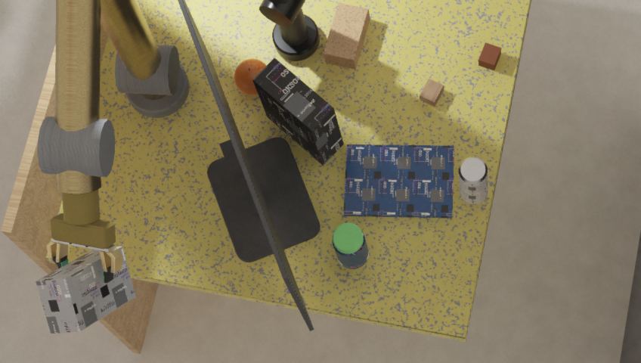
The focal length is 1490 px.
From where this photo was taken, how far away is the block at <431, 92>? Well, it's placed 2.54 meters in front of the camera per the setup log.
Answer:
2.54 meters
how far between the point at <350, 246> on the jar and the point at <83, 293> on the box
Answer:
Roughly 0.45 meters
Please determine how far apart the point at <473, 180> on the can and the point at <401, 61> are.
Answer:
Roughly 0.31 meters
